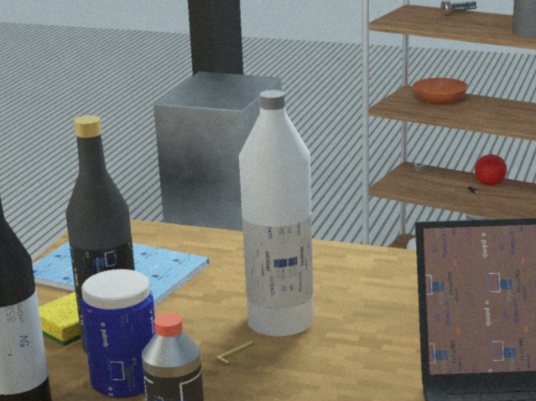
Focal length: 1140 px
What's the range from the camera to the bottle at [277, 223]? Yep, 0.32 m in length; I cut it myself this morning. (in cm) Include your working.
Physical span ≈ 32.0 cm, as given
Endpoints: (272, 90), (279, 335)
Span in pixels = √((279 - 272)² + (335 - 90)²) = 245 px
Depth = focal length × physical span / span in pixels = 1140 × 32.0 / 245 = 148.9 cm
